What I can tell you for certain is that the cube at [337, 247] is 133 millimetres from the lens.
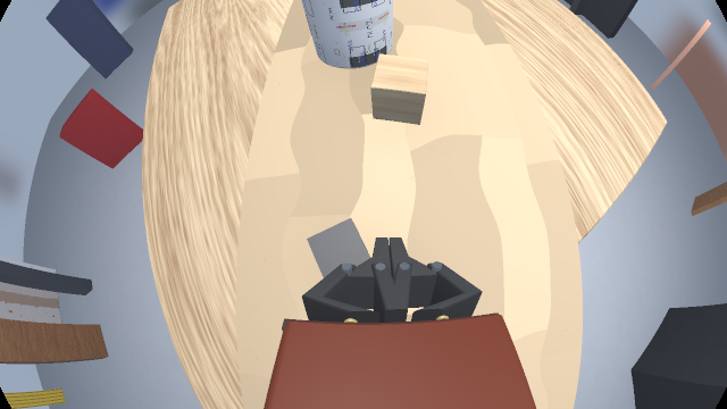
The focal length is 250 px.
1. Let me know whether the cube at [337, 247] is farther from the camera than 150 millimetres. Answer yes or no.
No.
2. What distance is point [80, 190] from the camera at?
1072 millimetres.
